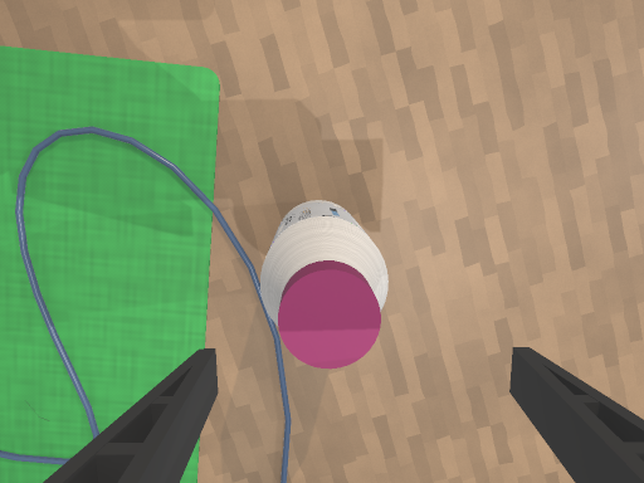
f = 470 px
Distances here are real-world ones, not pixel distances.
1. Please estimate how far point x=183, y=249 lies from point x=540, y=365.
0.198 metres
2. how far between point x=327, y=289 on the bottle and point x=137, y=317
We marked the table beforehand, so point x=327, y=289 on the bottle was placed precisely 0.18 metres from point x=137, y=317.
0.18 metres
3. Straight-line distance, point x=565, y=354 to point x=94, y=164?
0.3 metres
